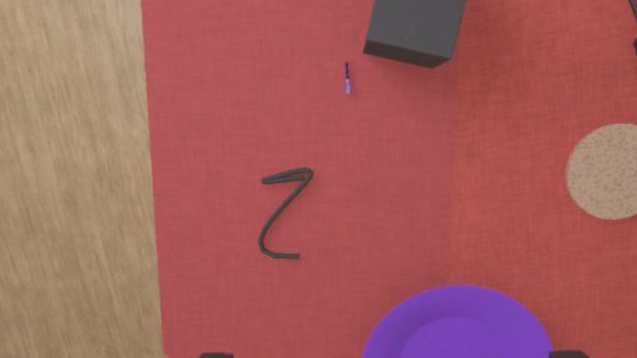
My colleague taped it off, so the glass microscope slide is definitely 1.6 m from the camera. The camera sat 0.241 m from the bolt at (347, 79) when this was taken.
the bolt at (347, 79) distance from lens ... 0.241 m.
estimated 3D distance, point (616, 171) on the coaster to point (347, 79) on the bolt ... 0.187 m.
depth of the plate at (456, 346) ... 0.268 m.
